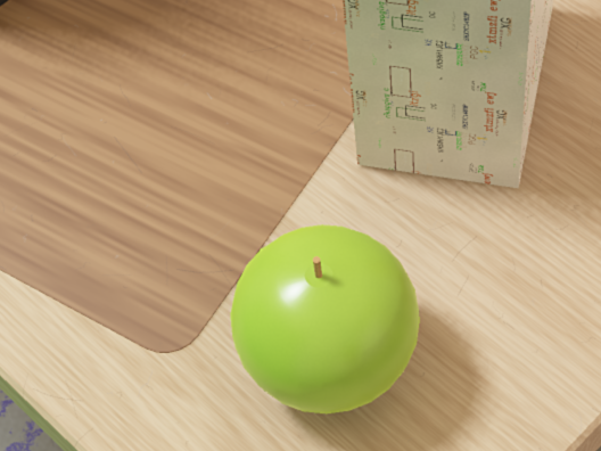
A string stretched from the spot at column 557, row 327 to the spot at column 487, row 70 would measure 0.099 meters.
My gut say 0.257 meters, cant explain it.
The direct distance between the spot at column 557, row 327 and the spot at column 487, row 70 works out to 0.099 meters.
